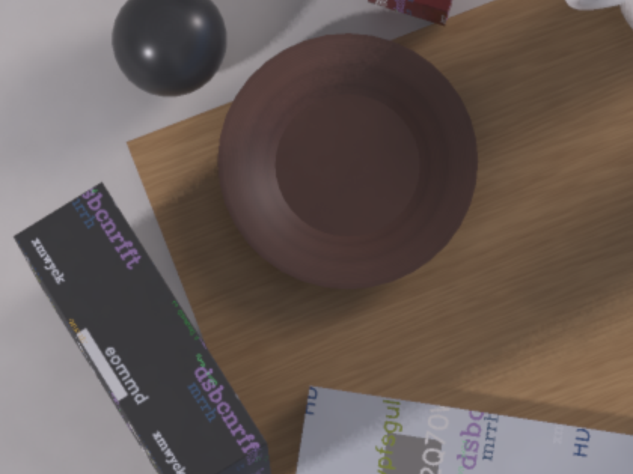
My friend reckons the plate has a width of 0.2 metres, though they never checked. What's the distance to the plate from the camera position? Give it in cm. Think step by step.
True size ≈ 15.0 cm
Edge pixels: (217, 161), (477, 161)
Apparent size = 477 - 217 = 260 px
Focal length ≈ 3350 px
Distance from the camera = focal length · true size / apparent size = 3350 · 15.0 / 260 = 193.3 cm
